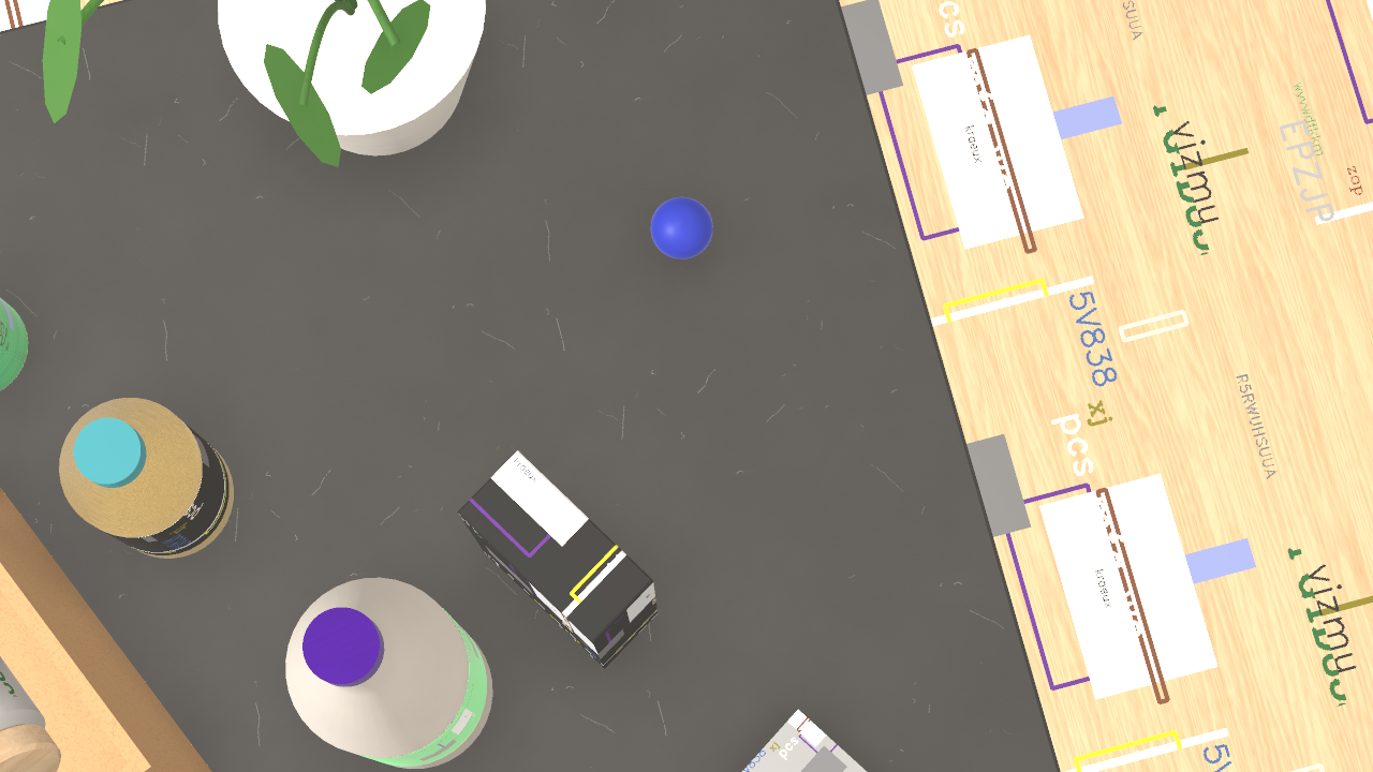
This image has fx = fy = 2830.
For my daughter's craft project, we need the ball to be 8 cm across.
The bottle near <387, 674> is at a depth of 114 cm.
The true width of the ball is 3 cm.
